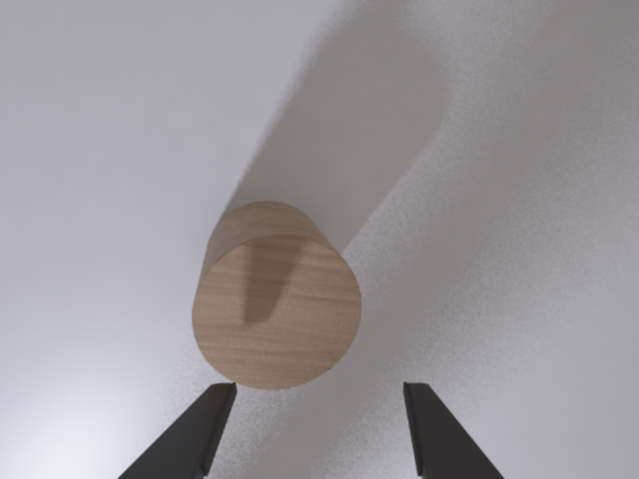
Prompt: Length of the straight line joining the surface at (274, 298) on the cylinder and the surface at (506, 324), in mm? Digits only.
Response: 175

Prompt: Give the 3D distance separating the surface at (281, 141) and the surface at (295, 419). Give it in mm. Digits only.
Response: 158

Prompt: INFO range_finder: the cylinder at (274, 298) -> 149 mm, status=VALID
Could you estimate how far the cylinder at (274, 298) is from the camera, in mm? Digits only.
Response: 149

